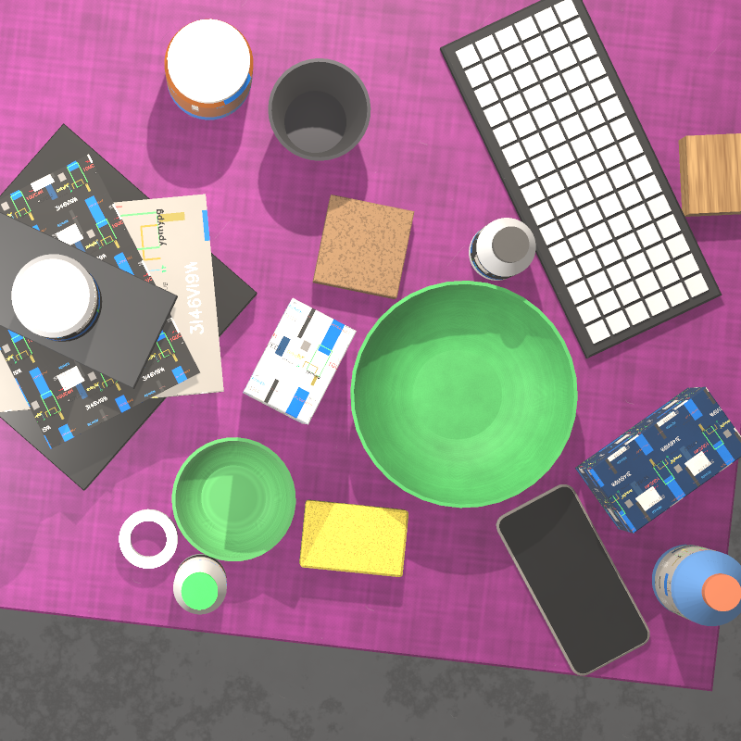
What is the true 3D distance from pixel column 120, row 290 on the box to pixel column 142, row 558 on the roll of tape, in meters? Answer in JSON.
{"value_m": 0.25}
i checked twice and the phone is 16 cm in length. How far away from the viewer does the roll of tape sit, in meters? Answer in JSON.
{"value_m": 2.18}
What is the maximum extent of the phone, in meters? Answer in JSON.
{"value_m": 0.16}
